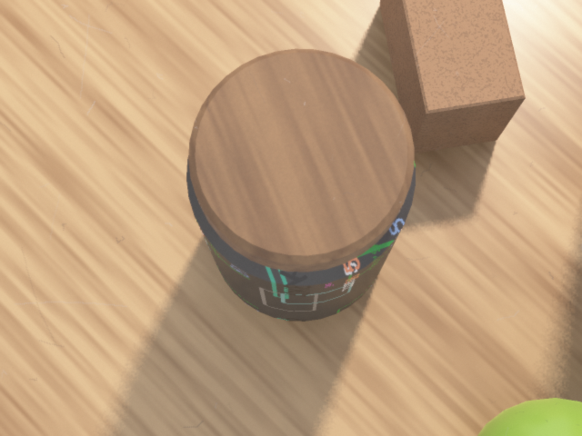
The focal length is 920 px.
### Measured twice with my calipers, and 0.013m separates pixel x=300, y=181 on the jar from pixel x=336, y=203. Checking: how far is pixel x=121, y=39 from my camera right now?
0.427m

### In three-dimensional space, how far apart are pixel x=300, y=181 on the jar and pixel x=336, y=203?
0.013m

